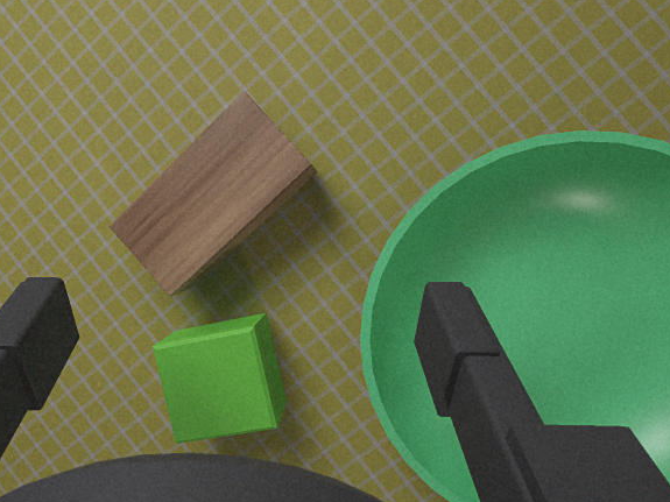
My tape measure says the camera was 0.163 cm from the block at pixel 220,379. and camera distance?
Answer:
0.163 cm can't be right. It looks like about 0.163 metres.
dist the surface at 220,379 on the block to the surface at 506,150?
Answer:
roughly 0.116 metres
